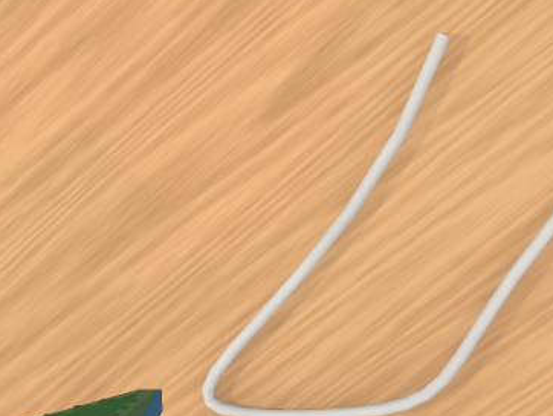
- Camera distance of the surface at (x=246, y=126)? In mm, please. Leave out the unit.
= 248
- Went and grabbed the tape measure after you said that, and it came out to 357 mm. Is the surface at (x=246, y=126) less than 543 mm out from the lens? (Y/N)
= Y
